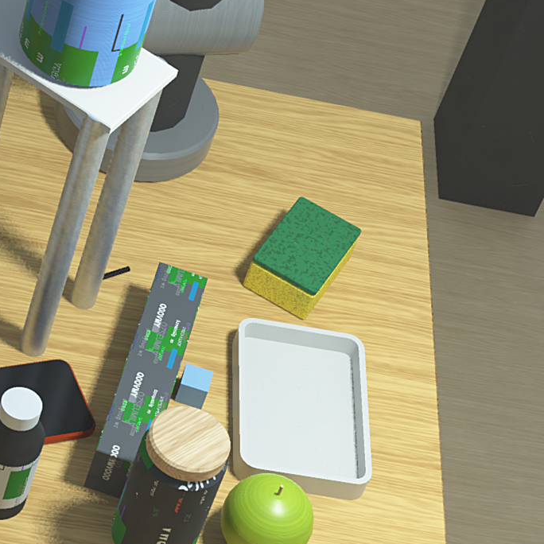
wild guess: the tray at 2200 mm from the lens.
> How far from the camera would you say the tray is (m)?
1.88 meters.
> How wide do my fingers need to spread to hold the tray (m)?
0.11 meters.
